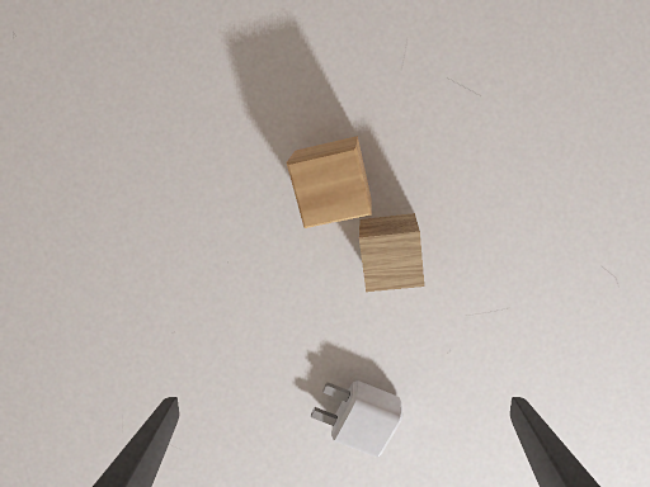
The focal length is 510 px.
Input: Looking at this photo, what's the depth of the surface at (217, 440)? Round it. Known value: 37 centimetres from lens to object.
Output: 37 centimetres
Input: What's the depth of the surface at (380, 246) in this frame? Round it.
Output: 27 centimetres
